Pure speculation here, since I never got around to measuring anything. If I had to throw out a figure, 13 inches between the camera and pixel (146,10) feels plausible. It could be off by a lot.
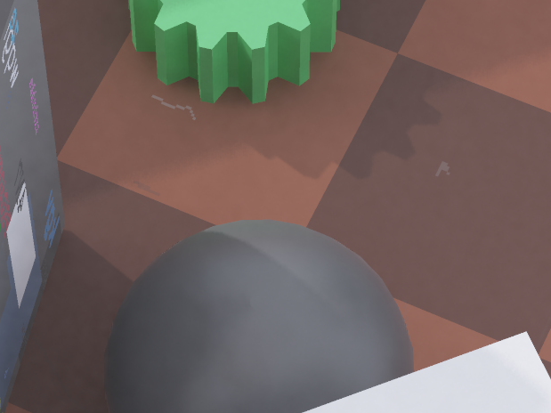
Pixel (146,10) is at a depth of 16.1 inches.
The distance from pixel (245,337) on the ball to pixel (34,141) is 1.6 inches.
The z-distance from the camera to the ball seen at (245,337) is 13.9 inches.
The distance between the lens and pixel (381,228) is 15.9 inches.
